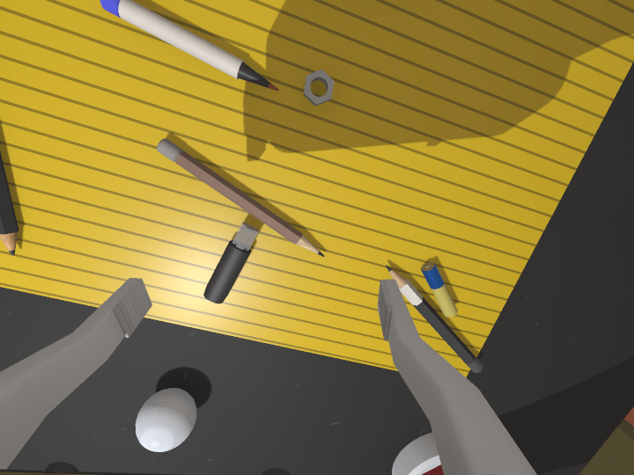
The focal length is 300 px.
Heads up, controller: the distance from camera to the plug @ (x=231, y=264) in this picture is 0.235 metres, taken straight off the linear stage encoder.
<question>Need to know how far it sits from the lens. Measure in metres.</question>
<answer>0.235 metres</answer>
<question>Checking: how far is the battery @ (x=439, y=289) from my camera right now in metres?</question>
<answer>0.261 metres</answer>
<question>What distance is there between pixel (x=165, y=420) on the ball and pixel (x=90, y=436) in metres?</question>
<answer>0.12 metres</answer>
